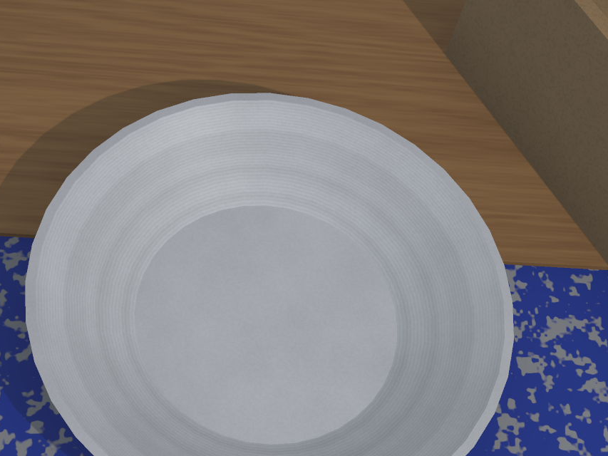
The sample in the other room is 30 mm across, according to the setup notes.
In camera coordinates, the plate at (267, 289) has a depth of 415 mm.
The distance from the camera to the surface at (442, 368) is 401 mm.
